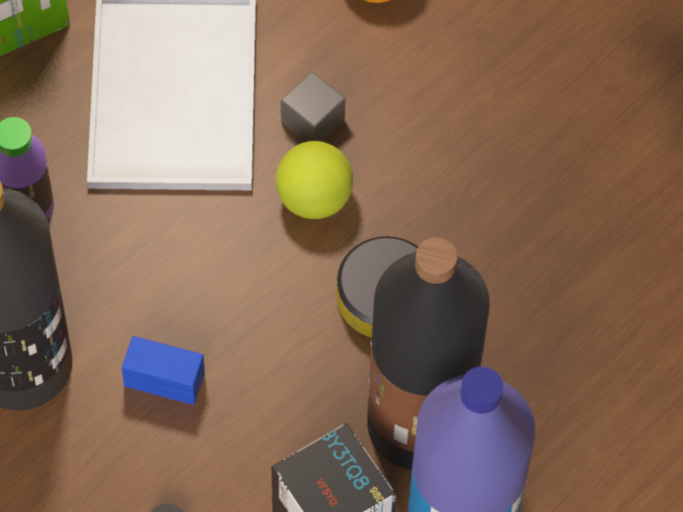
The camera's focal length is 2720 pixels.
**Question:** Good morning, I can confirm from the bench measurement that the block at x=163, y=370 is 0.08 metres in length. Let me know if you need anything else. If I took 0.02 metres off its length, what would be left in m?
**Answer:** 0.06 metres.

